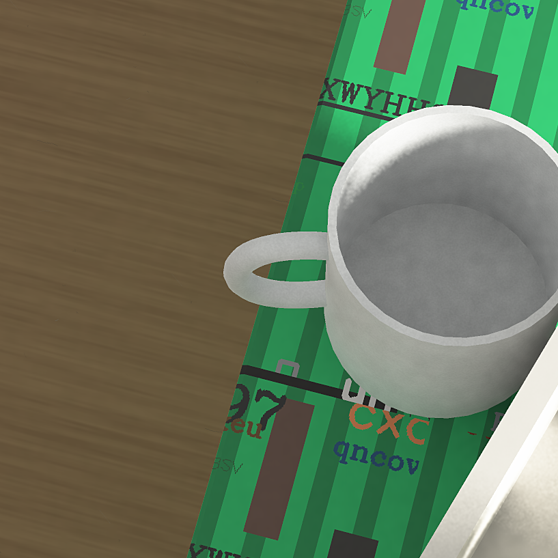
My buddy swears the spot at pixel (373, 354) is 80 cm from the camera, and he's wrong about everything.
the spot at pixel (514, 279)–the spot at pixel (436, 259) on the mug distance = 3.1 cm
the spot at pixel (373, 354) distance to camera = 71.9 cm
